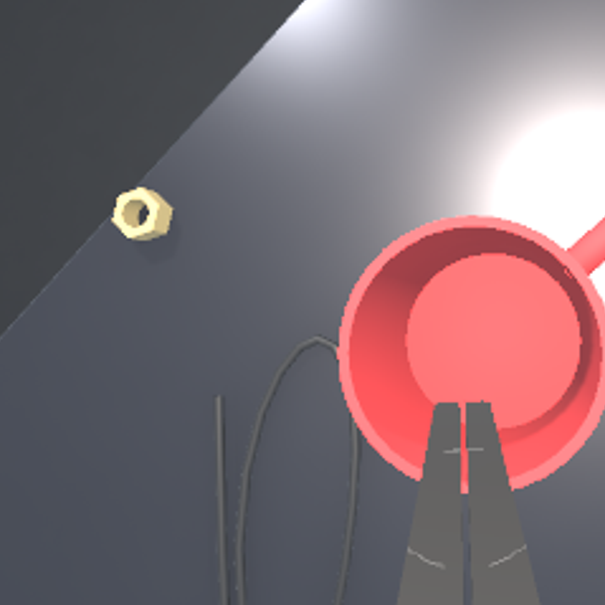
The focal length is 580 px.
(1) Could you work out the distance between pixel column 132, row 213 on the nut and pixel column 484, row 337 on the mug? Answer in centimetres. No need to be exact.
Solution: A string stretched from pixel column 132, row 213 on the nut to pixel column 484, row 337 on the mug would measure 16 centimeters.
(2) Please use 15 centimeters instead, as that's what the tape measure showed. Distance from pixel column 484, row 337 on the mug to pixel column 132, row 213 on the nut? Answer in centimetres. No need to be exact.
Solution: A straight line from pixel column 132, row 213 on the nut to pixel column 484, row 337 on the mug would be 15 centimeters long.
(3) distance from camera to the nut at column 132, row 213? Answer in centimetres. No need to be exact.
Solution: The distance between the lens and the nut at column 132, row 213 is 26 centimeters.
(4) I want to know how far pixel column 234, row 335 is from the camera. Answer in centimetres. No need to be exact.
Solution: The distance between the lens and pixel column 234, row 335 is 24 centimeters.
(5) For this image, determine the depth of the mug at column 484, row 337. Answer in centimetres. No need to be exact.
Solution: Along the camera's viewing axis, the mug at column 484, row 337 is 20 centimeters out.
